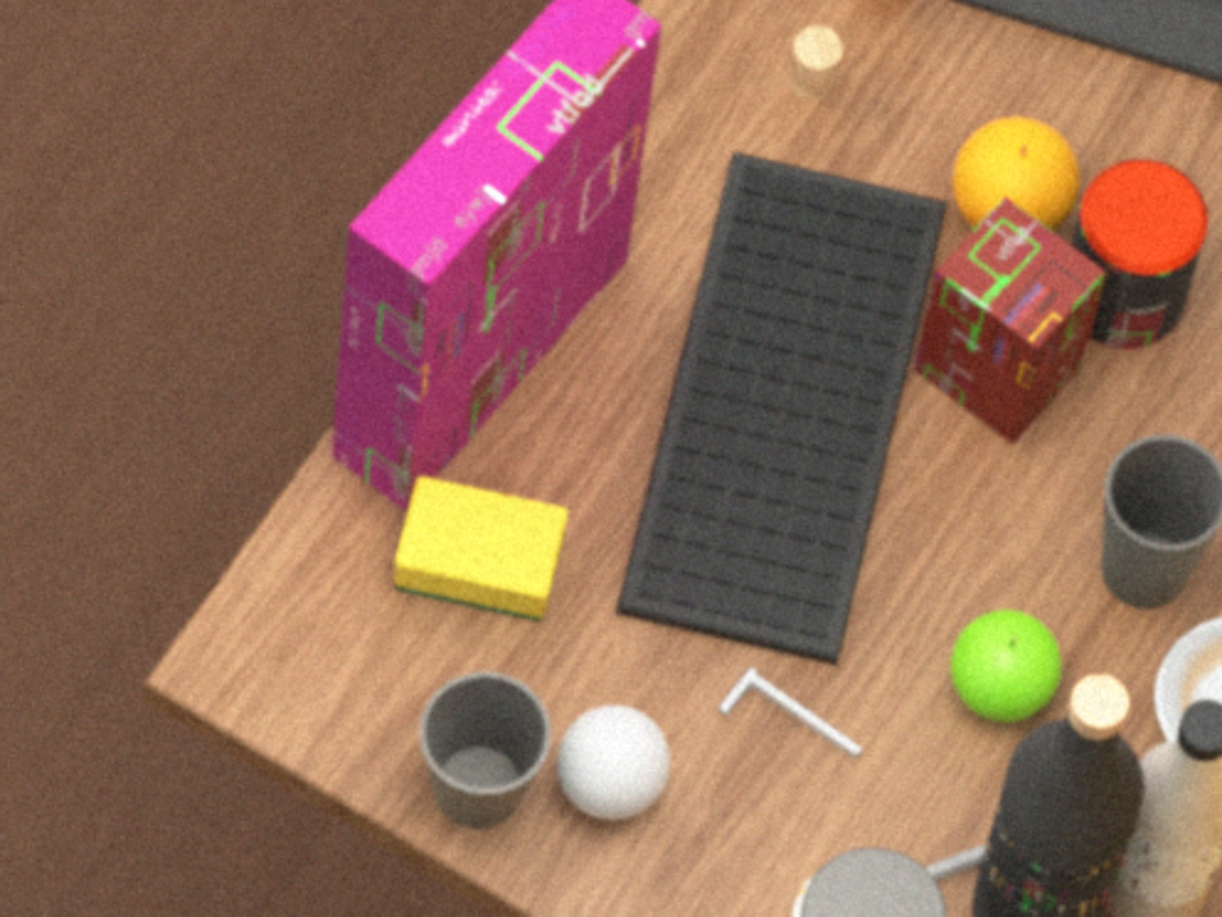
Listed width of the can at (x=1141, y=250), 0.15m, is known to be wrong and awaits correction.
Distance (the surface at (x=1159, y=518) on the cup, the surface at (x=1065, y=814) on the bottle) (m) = 0.33
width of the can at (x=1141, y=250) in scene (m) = 0.07
